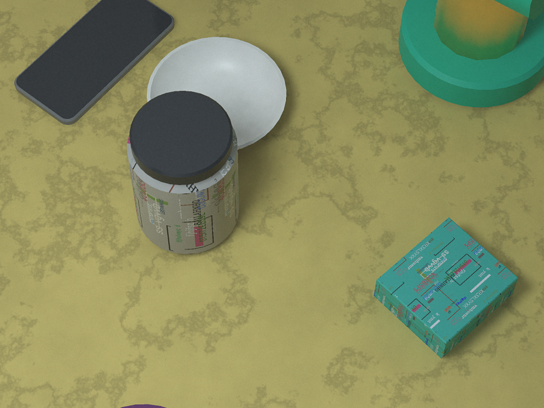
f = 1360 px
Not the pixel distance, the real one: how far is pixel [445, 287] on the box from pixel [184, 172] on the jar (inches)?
9.1 inches
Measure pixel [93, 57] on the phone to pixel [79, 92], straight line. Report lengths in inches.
1.5 inches
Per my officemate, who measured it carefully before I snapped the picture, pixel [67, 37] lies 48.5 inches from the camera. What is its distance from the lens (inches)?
48.5 inches
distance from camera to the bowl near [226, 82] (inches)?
47.8 inches
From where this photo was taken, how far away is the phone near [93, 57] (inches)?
48.1 inches
